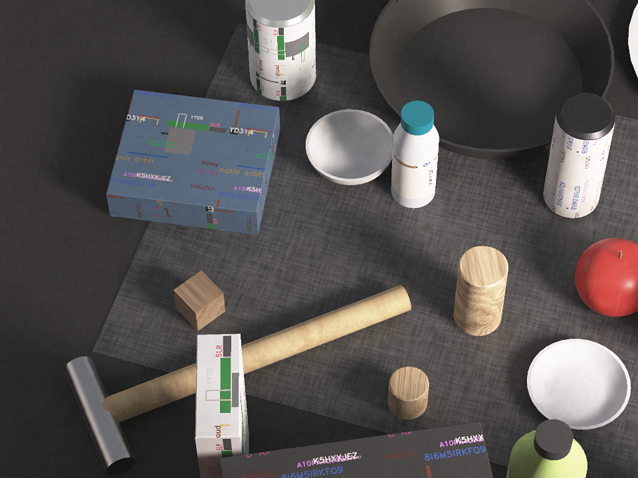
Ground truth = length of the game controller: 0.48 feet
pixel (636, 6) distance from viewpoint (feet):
6
